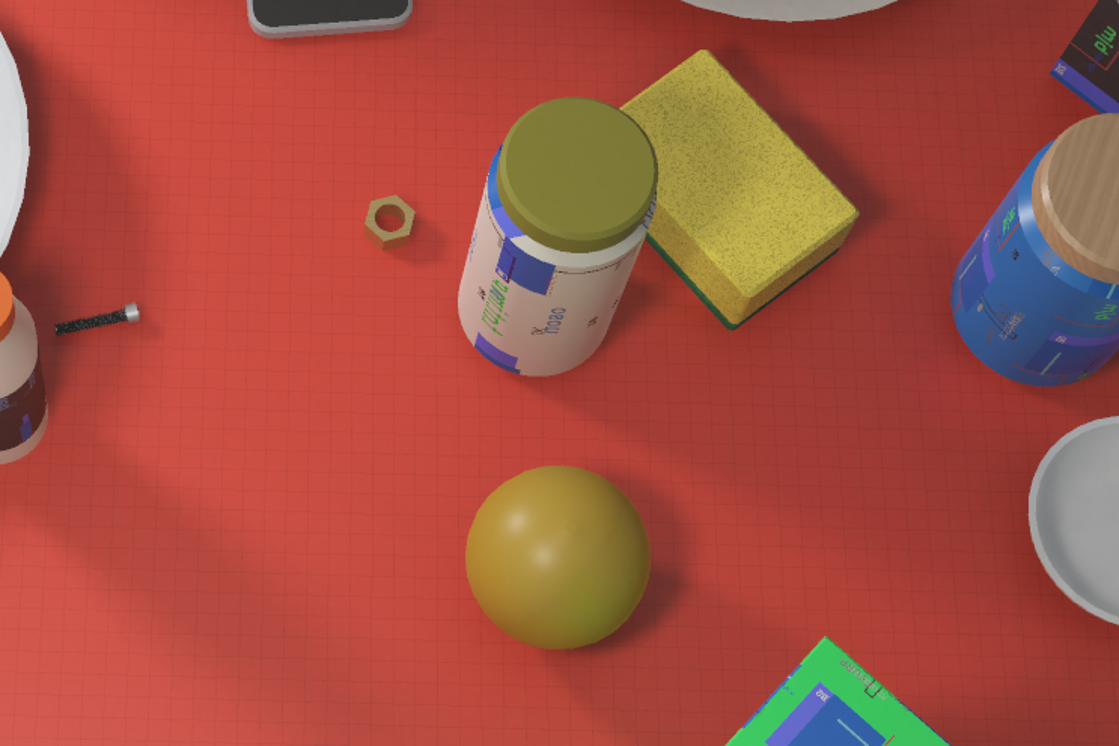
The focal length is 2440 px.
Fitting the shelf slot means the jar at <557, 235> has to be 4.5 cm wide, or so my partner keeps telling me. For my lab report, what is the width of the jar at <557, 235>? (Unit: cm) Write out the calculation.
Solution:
Depth: about 91.4 cm
Edge pixels: (479, 210), (633, 262)
Size in the image = sqrt((633 - 479)^2 + (262 - 210)^2) = 163 px
Real size = depth * size in the image / focal length = 91.4 * 163 / 2440 = 6.1 cm
